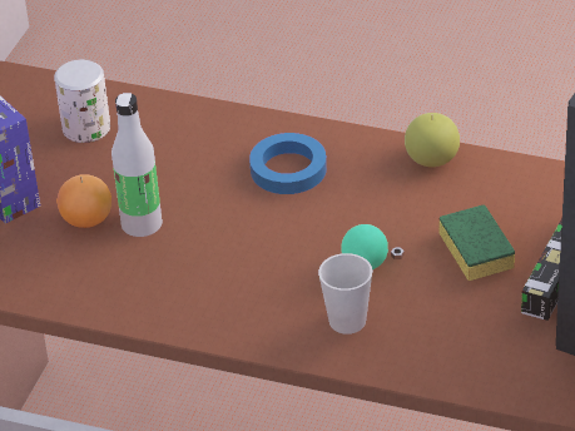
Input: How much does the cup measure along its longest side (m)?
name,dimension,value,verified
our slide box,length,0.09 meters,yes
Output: Approximately 0.11 meters.
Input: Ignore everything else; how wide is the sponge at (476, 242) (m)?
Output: Approximately 0.08 meters.
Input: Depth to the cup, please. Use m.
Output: Approximately 2.9 meters.
